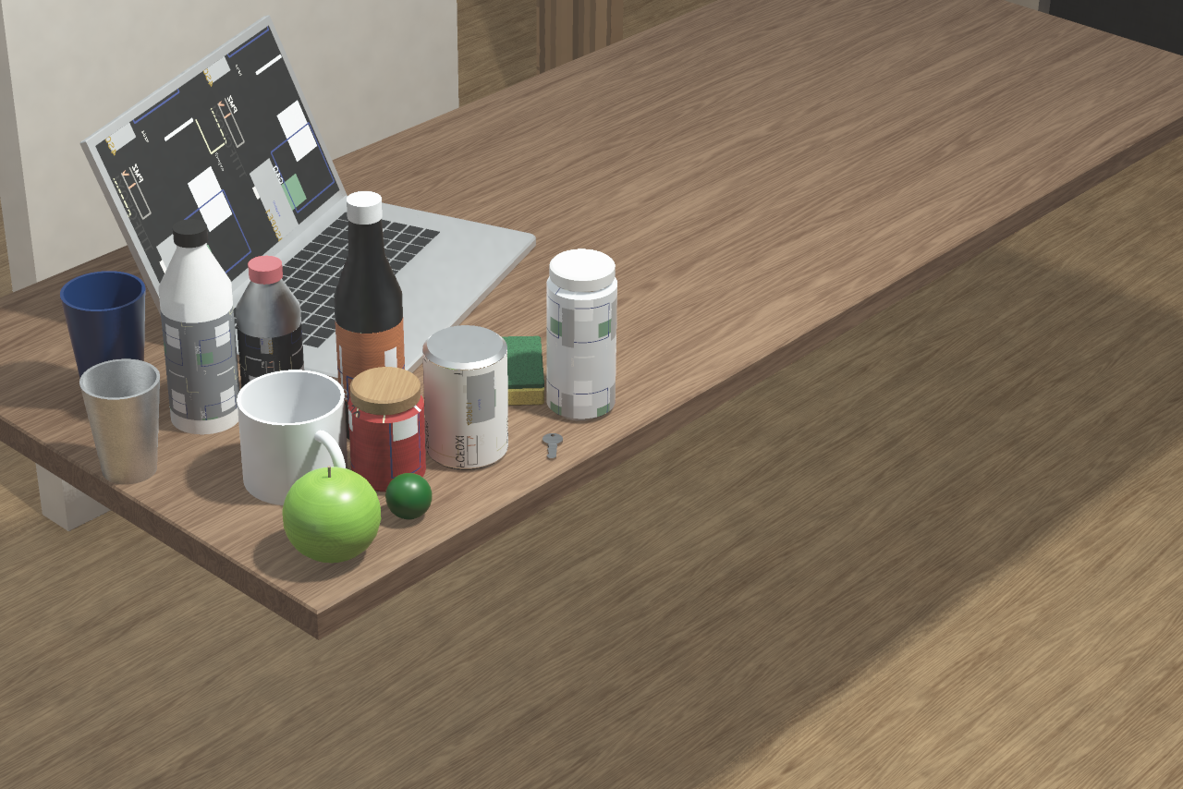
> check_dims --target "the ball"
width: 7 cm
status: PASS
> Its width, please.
7 cm
